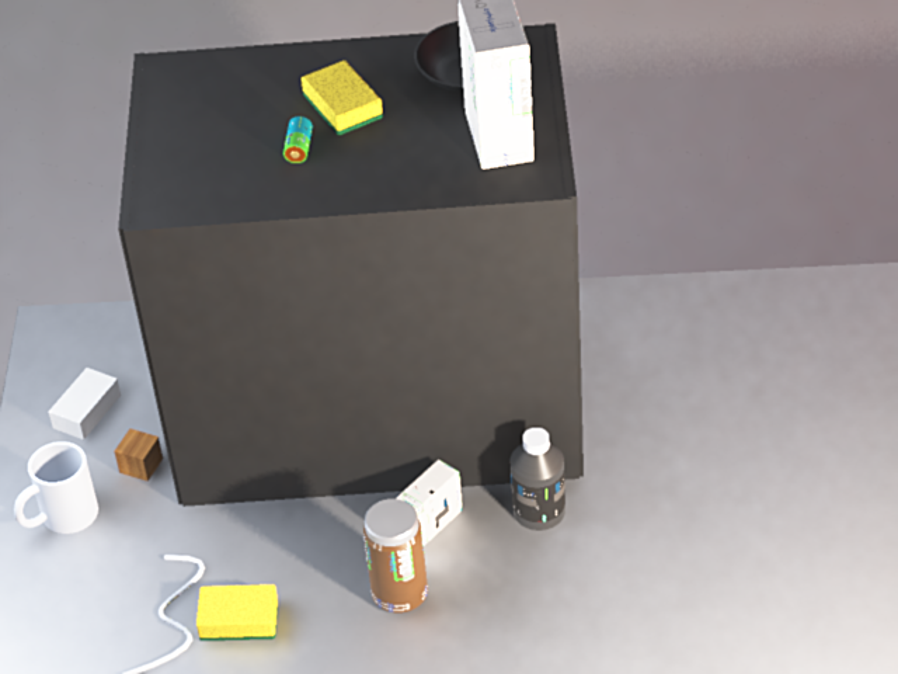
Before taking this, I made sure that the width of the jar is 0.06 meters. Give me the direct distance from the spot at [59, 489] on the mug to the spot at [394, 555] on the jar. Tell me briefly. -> 0.41 meters
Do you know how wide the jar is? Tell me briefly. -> 0.06 meters wide.
